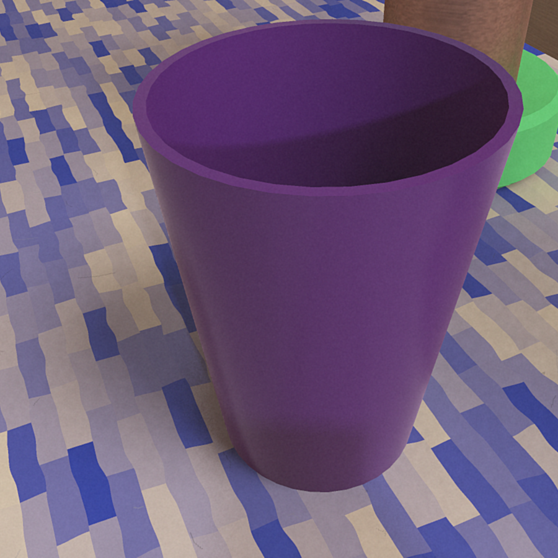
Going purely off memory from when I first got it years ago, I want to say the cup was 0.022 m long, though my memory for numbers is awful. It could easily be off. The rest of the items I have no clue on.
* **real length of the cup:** 0.115 m
